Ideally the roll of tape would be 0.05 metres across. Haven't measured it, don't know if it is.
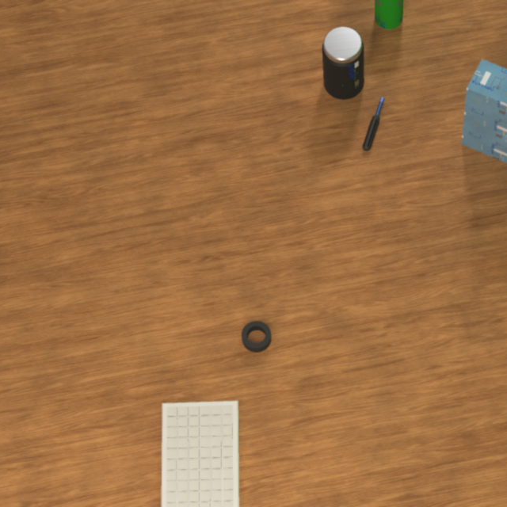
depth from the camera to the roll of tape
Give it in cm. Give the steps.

True size: about 5.1 cm
Edge pixels: (242, 336), (271, 336)
Size in the image = 271 - 242 = 29 px
Focal length: about 1830 px
Depth = focal length * true size / size in the image = 1830 * 5.1 / 29 = 321.8 cm
